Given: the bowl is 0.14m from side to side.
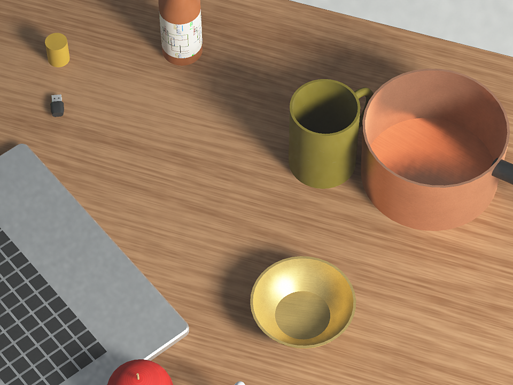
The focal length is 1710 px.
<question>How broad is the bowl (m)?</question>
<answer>0.14</answer>
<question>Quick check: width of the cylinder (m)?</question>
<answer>0.03</answer>
